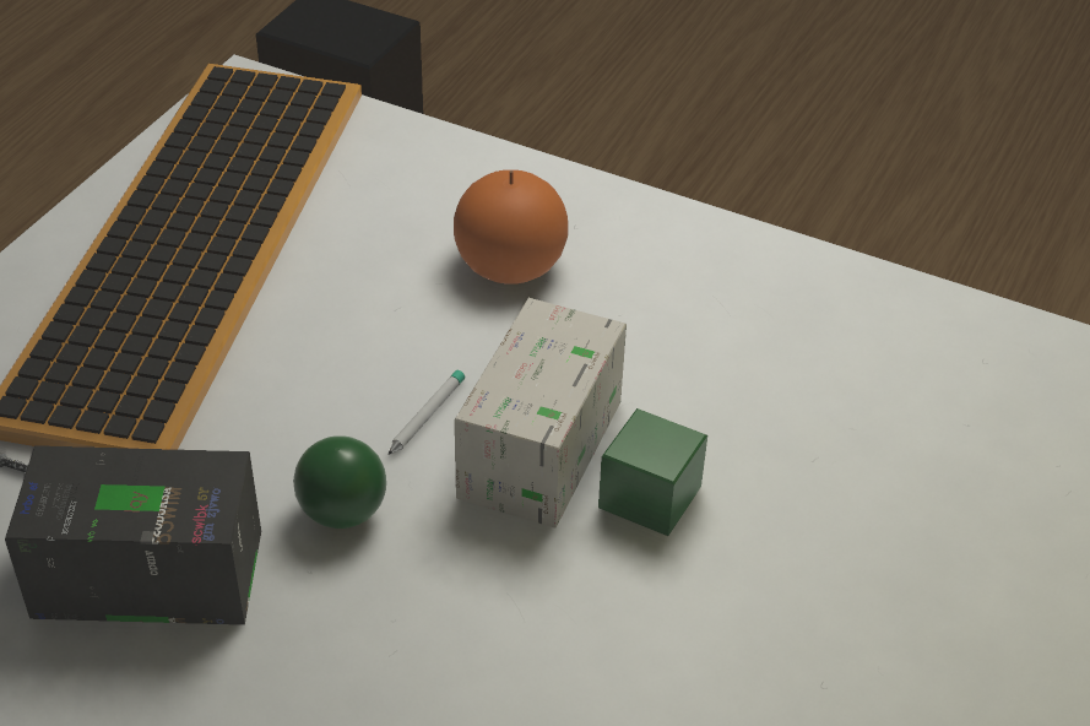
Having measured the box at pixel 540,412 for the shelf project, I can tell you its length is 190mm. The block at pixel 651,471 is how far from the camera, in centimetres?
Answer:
136.5 cm
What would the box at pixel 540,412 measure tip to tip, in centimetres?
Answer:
19 cm
